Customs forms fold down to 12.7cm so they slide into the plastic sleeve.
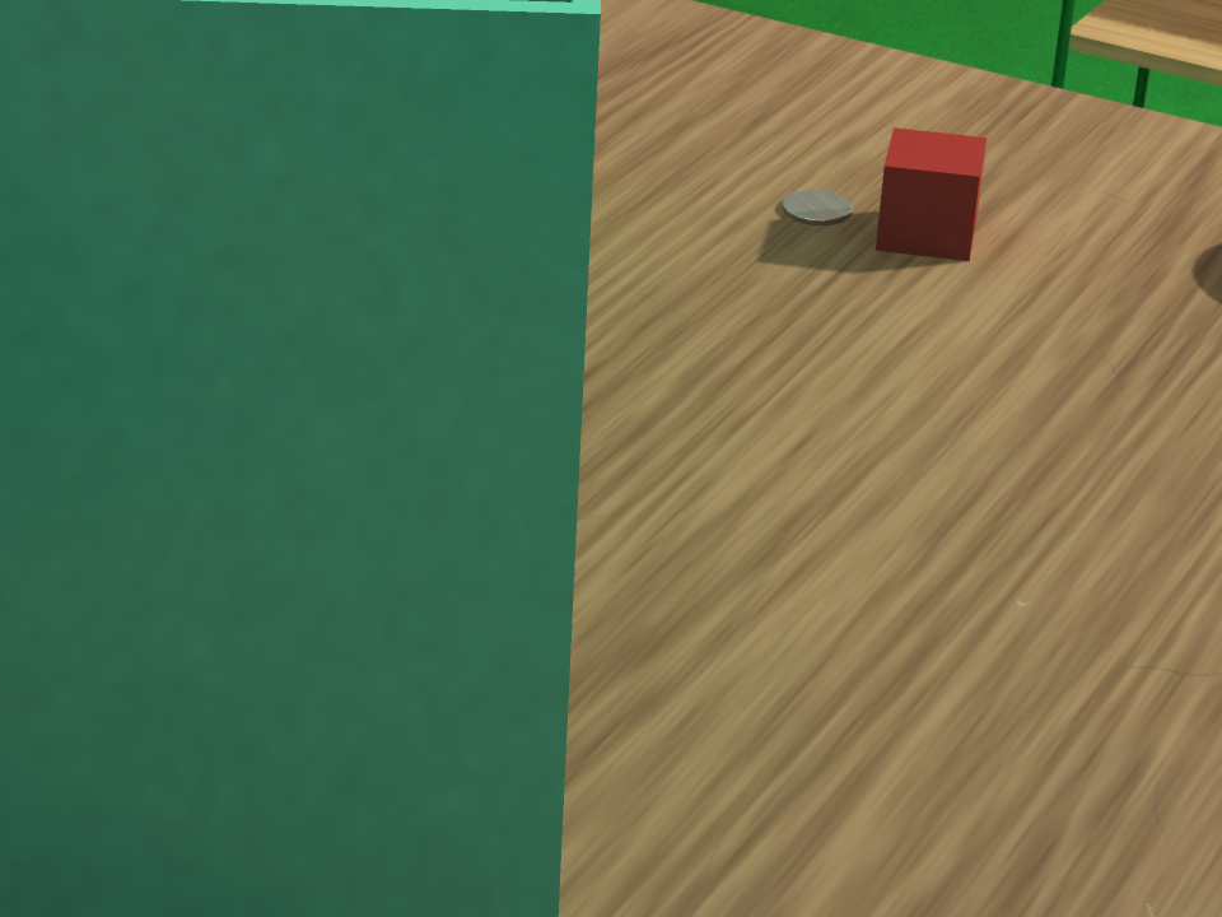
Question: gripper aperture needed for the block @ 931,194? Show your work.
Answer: Depth ≈ 88.2 cm
Opposite edges: (882, 188), (977, 199)
Apparent size = √((977 - 882)² + (199 - 188)²) = 96 px
Focal length ≈ 2910 px
True size = depth · apparent size / focal length = 88.2 · 96 / 2910 = 2.9 cm
